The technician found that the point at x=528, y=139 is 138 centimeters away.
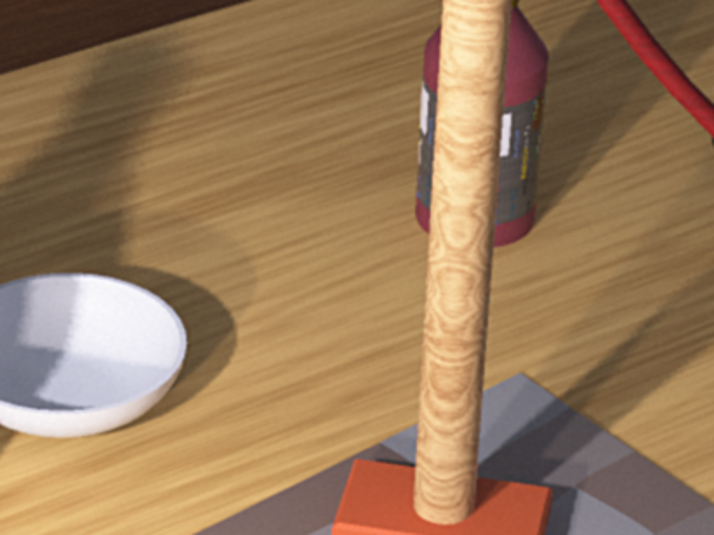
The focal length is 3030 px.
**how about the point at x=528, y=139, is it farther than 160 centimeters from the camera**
no

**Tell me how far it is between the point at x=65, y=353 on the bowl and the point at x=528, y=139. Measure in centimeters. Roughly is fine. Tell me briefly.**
I get 24 centimeters.

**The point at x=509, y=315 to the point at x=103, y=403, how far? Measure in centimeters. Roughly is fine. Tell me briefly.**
Straight line: 19 centimeters.

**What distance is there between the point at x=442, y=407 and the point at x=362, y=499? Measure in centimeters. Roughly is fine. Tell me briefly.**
It comes to 7 centimeters.

